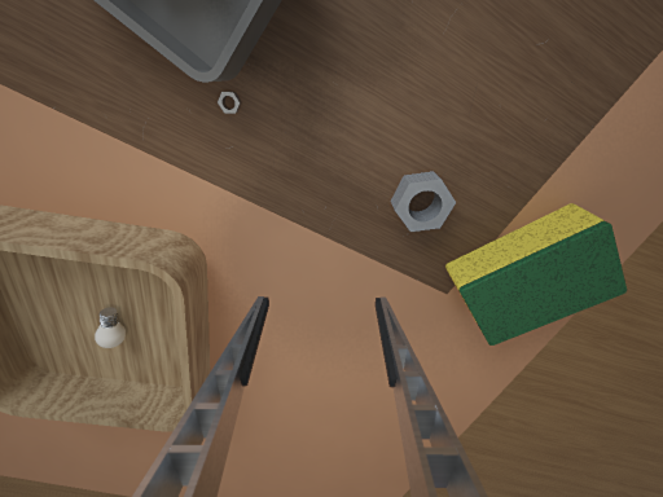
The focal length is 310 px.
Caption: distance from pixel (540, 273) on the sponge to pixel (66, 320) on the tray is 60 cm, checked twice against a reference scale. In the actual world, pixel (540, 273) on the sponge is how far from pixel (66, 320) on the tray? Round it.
The vector from pixel (540, 273) on the sponge to pixel (66, 320) on the tray has a length of 60 cm.
